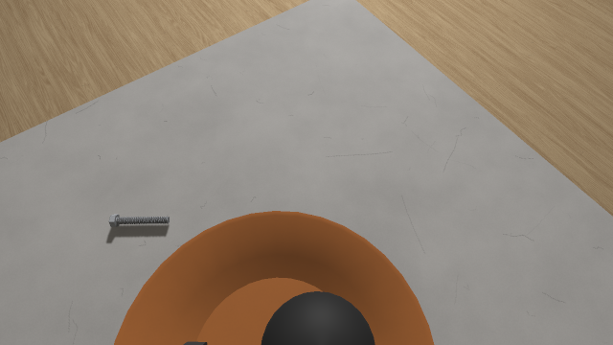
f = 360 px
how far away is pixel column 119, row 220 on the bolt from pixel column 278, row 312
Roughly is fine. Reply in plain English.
The direct distance between pixel column 119, row 220 on the bolt and pixel column 278, row 312 works out to 13 centimetres.
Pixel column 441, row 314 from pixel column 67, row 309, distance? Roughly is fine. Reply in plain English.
Measured point to point, pixel column 441, row 314 and pixel column 67, row 309 are 22 centimetres apart.
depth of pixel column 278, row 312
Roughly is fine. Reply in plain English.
Pixel column 278, row 312 sits 18 centimetres from the camera.
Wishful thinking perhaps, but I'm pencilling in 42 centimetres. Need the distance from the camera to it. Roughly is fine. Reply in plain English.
The range from the camera to pixel column 278, row 312 is 18 centimetres.
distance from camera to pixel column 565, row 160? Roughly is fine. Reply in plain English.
Relative to the camera, pixel column 565, row 160 sits at a depth of 106 centimetres.
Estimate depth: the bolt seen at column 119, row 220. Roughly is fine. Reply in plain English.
The depth at the bolt seen at column 119, row 220 is 24 centimetres.
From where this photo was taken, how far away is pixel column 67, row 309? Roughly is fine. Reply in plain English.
The distance between the lens and pixel column 67, row 309 is 22 centimetres.
